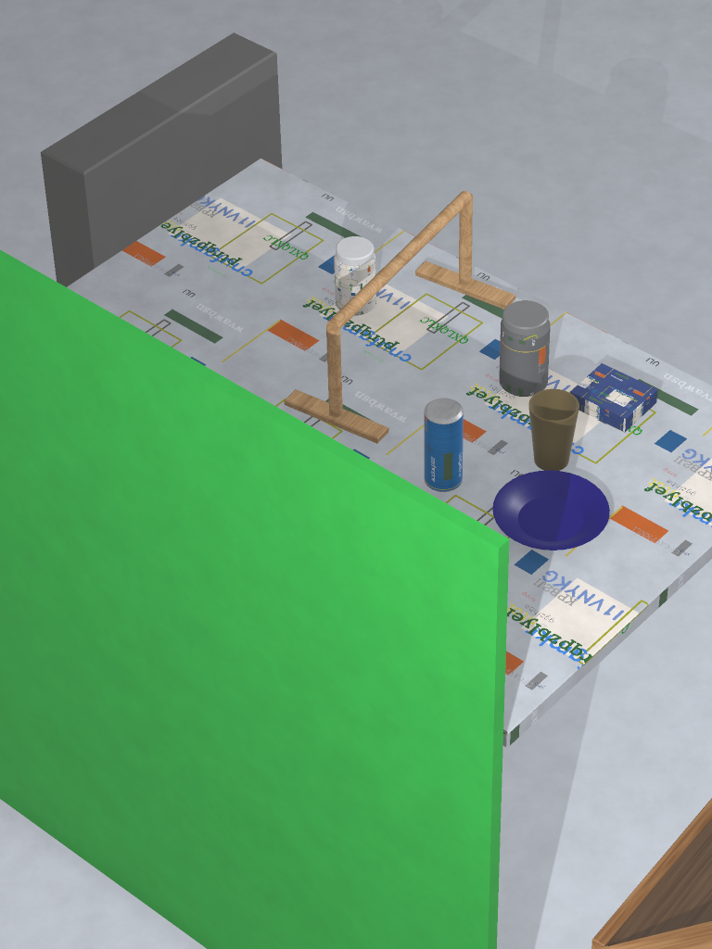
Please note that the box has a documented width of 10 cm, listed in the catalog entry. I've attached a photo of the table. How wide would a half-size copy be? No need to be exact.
5 cm
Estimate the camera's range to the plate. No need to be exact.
Roughly 336 cm
